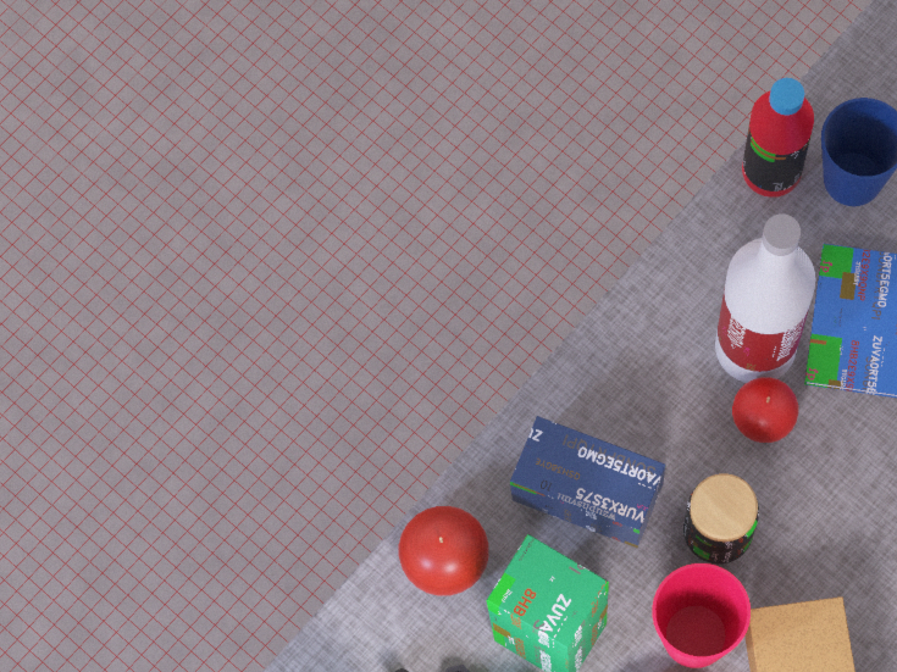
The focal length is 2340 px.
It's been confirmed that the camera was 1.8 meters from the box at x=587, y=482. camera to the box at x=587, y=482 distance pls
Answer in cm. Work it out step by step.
Distance ≈ 180.0 cm (given)
No estimate is needed, so the answer is 180.0 cm.
